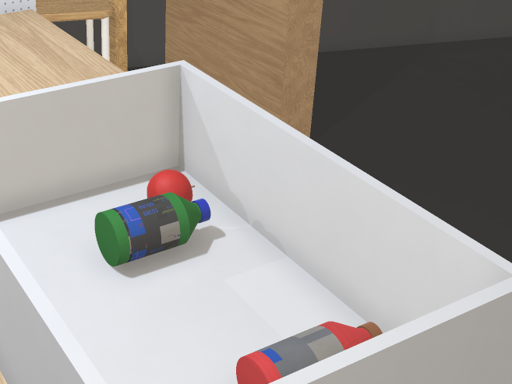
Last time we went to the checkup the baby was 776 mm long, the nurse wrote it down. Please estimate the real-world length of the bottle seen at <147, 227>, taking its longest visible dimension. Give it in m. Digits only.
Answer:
0.151
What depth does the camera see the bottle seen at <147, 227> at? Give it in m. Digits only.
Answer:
0.973
